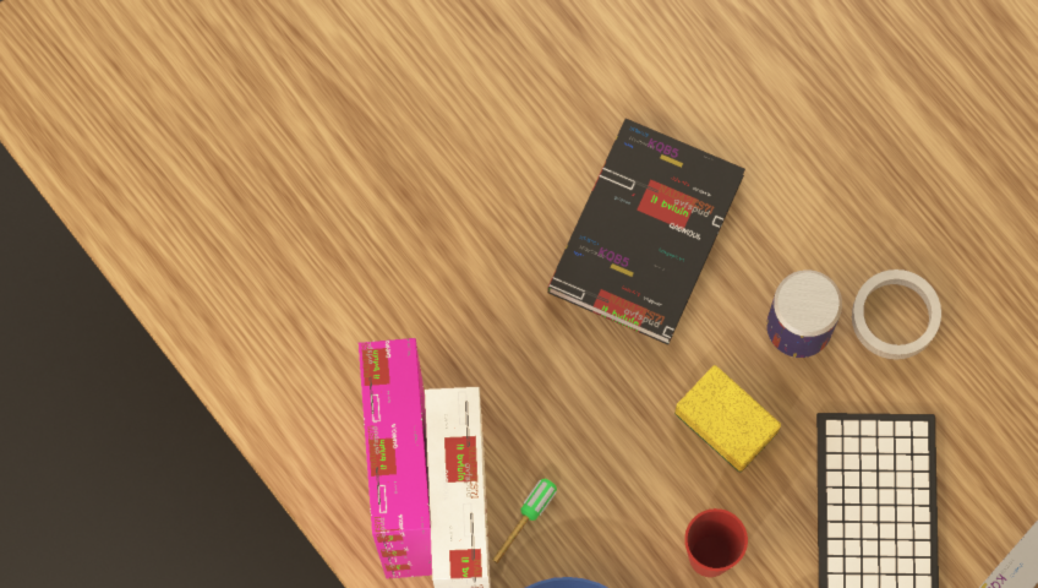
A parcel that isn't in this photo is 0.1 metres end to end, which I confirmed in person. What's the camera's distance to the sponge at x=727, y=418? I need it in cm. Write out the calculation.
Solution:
Actual size ≈ 10.2 cm
Edges: (693, 387), (762, 450)
Apparent size = √((762 − 693)² + (450 − 387)²) = 93 px
Focal length ≈ 2930 px
Distance = focal length × actual size / apparent size = 2930 × 10.2 / 93 = 321.4 cm
